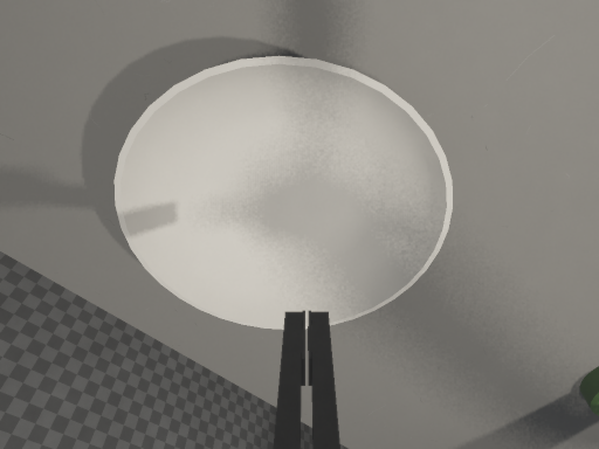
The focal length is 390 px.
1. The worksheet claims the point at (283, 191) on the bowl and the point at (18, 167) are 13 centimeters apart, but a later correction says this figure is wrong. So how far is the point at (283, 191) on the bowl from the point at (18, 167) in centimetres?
about 15 centimeters
